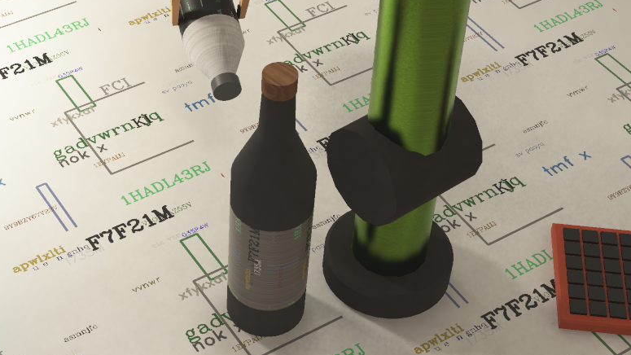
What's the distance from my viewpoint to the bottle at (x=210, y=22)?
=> Roughly 1.376 metres
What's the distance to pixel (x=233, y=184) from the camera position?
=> Roughly 1.161 metres
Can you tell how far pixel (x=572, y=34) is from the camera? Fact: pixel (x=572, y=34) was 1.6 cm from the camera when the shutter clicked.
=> I think there's been a mix-up: it looks like 1.631 metres, not 1.6 cm.
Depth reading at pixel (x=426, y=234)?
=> Roughly 1.274 metres
